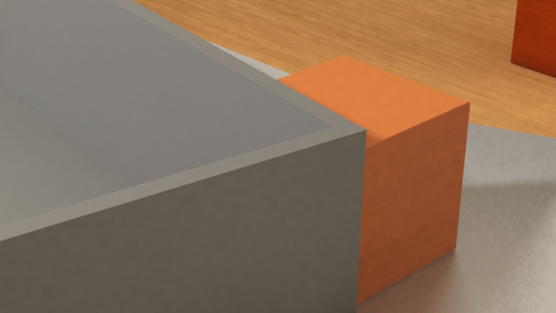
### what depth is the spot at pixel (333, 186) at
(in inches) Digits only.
13

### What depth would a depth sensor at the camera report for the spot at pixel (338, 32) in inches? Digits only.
94

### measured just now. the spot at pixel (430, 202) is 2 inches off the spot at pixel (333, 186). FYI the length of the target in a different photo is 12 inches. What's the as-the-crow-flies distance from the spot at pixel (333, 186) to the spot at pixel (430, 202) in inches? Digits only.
2

